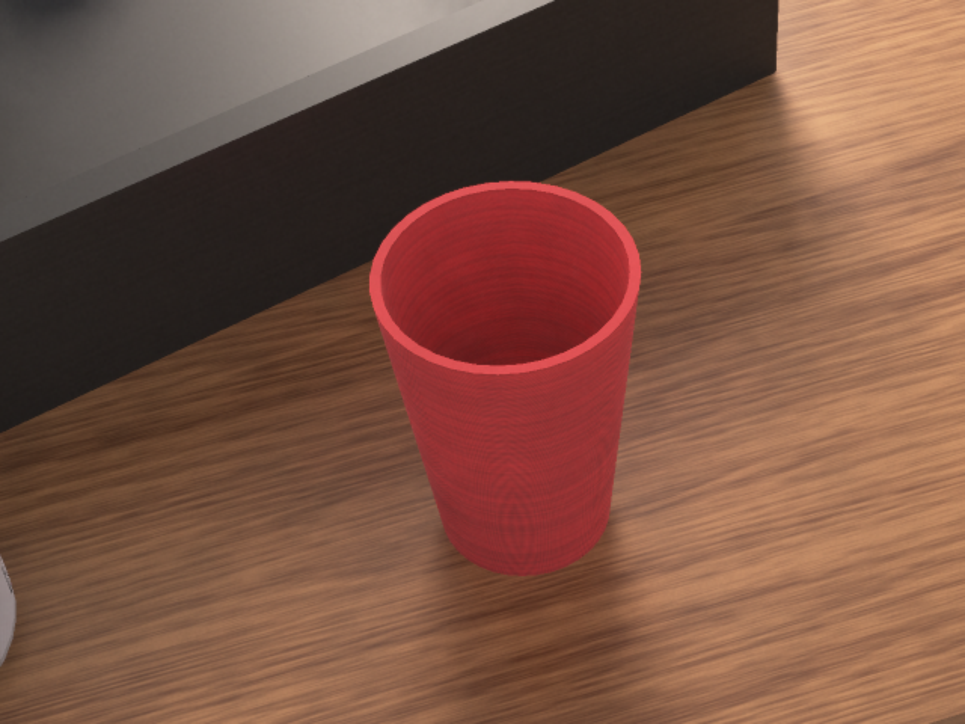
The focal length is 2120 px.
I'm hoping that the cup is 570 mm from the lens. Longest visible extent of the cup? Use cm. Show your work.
Distance ≈ 61.2 cm
Opposite edges: (468, 558), (517, 182)
Size in pixels = sqrt((517 - 468)^2 + (558 - 182)^2) = 379 px
Physical size = distance * size in pixels / focal length = 61.2 * 379 / 2120 = 10.9 cm
